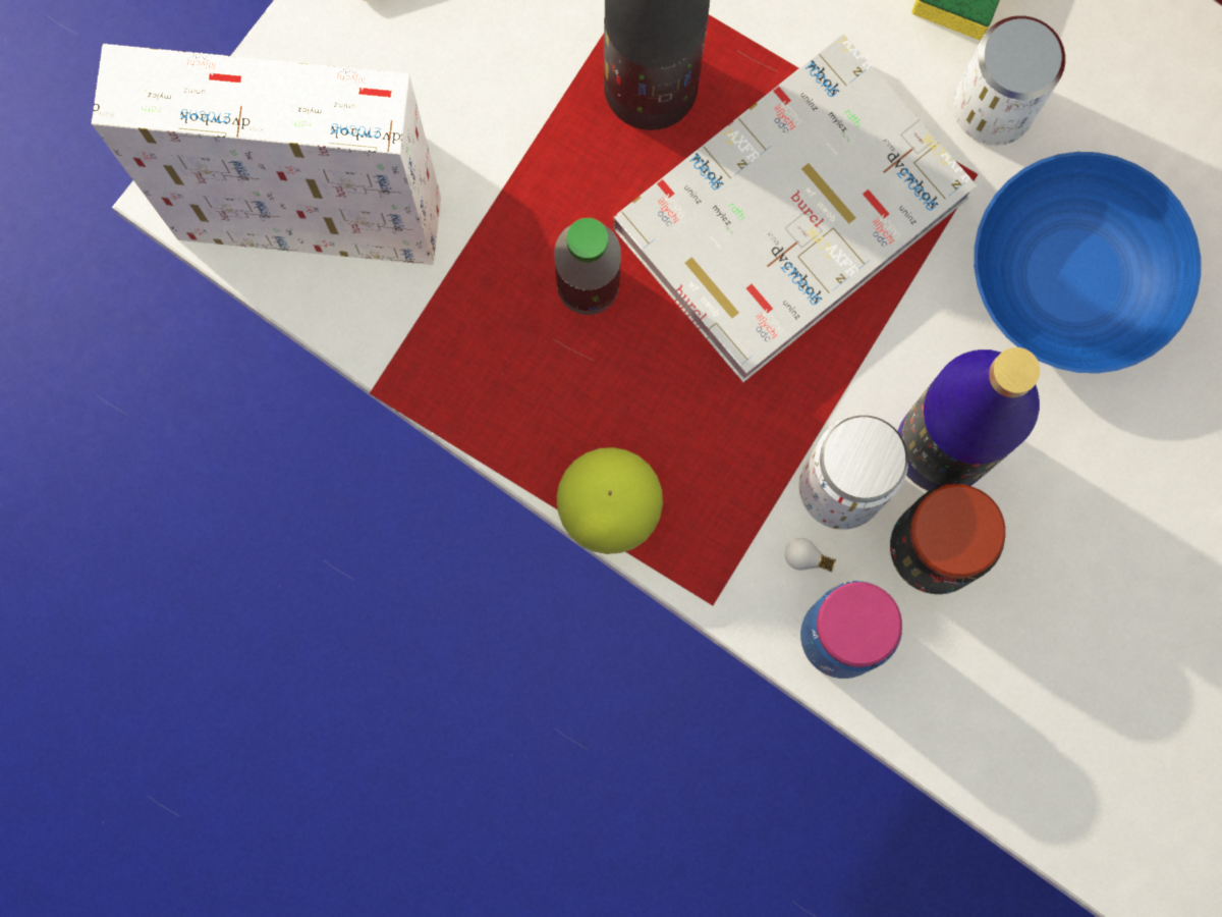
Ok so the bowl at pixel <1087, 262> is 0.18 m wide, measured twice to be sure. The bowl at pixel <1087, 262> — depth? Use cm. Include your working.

Real size ≈ 18.0 cm (your figure)
Opposite edges: (974, 262), (1200, 262)
Size in the image = 1200 - 974 = 226 px
Focal length ≈ 2180 px
Distance = focal length × real size / size in the image = 2180 × 18.0 / 226 = 173.6 cm
